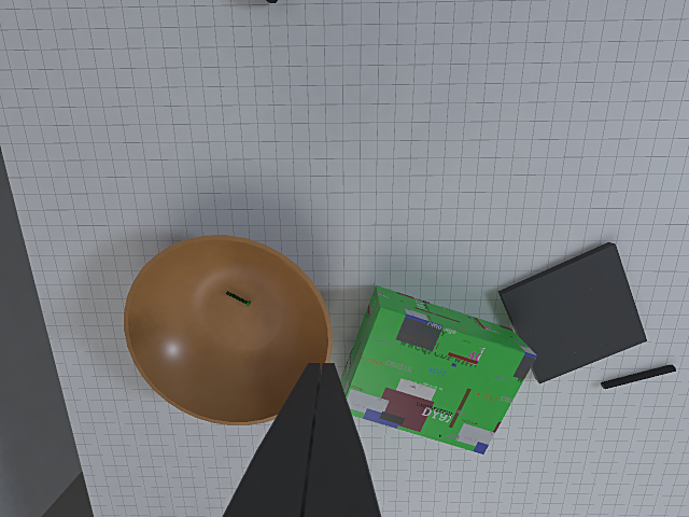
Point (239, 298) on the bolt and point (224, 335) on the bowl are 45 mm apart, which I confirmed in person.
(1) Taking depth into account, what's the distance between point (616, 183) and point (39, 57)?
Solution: approximately 496 mm
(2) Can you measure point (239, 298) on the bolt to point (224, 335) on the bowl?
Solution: 45 mm
